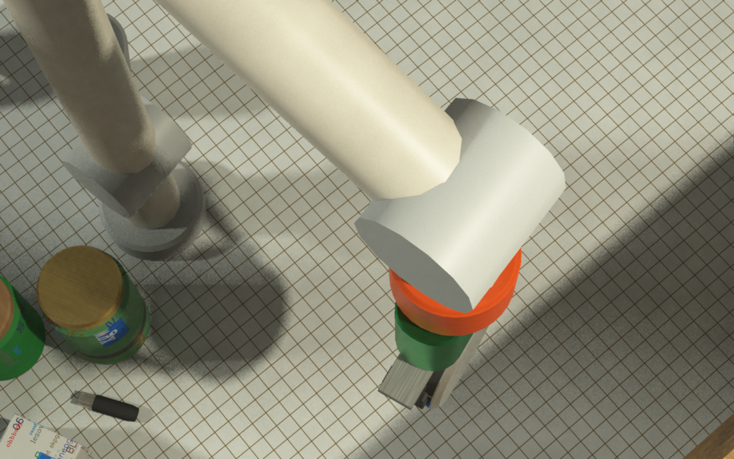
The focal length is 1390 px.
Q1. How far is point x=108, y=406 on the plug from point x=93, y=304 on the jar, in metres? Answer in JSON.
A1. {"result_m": 0.137}

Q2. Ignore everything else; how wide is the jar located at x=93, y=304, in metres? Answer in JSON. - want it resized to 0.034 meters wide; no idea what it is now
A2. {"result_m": 0.071}

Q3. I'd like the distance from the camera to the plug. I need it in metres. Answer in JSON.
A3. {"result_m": 1.192}

